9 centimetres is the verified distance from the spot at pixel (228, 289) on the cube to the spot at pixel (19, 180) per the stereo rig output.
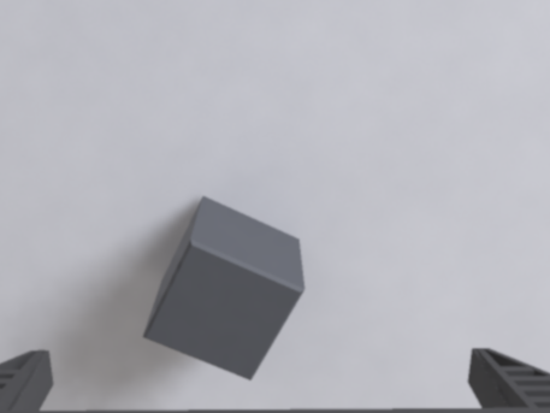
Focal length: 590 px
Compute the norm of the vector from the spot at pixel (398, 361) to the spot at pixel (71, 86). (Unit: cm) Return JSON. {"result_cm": 17}
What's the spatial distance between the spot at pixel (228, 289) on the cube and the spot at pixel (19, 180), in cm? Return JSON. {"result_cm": 9}
